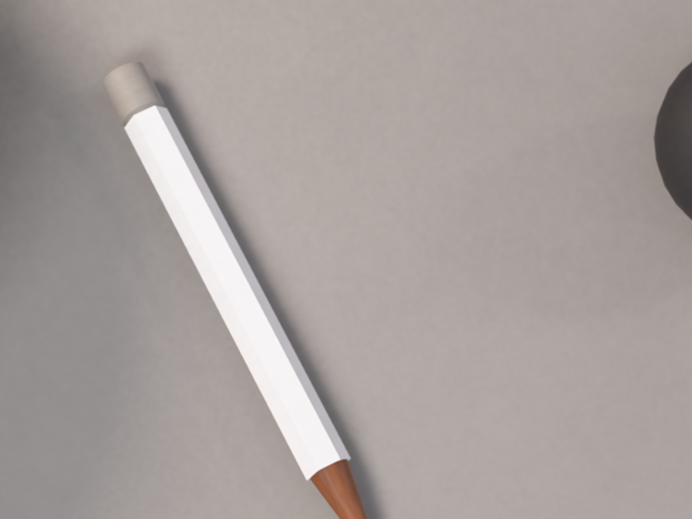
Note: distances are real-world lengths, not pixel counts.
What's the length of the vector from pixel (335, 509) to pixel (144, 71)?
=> roughly 0.104 m
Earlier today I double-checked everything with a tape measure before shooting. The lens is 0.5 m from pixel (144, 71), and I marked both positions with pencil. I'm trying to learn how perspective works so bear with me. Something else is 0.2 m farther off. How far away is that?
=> That comes to 0.7 m.
